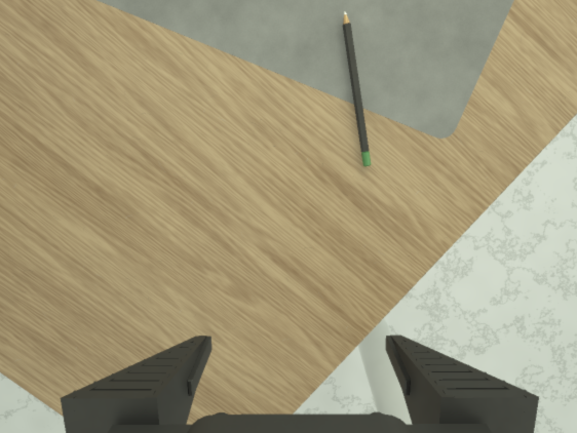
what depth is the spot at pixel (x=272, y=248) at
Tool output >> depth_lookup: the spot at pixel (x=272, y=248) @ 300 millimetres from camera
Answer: 300 millimetres
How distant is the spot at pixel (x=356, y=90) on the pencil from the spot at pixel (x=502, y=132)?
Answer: 116 millimetres
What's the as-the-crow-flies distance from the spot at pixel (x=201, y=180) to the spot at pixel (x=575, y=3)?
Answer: 302 millimetres
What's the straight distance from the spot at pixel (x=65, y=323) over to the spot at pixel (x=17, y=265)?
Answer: 61 millimetres
